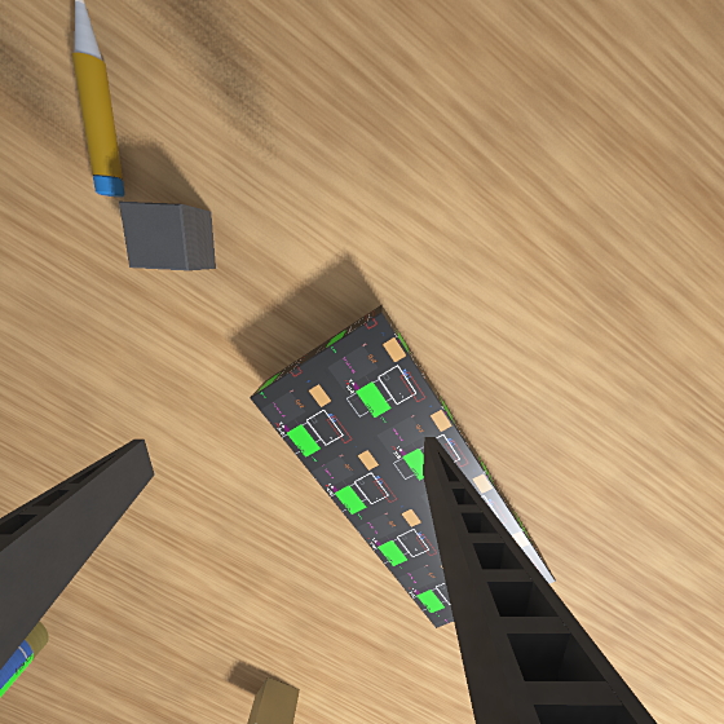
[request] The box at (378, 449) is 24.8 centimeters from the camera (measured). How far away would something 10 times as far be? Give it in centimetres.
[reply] 248 centimeters
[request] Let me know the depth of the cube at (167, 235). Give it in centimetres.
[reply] 20.7 centimeters
